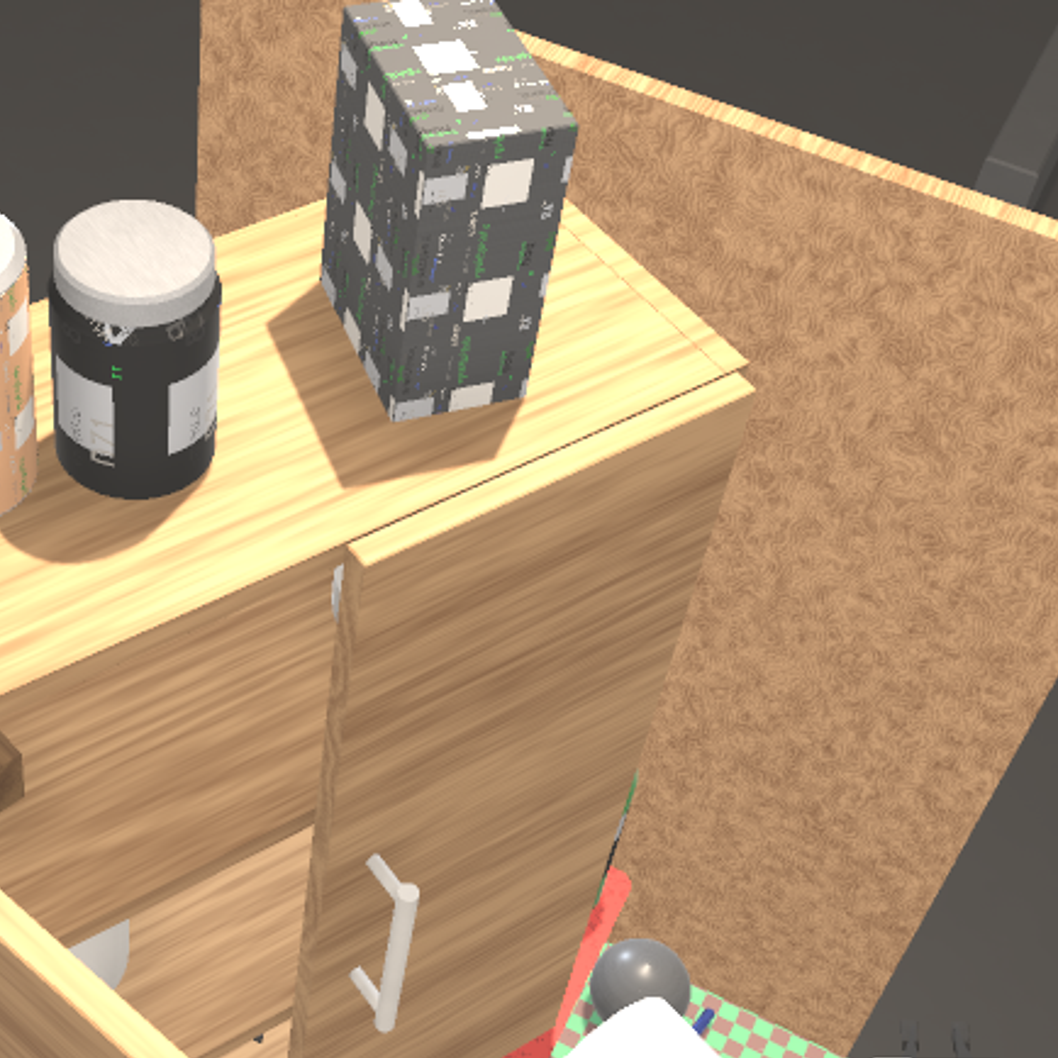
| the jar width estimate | 6.5 centimeters |
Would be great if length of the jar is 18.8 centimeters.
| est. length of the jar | 12.1 centimeters |
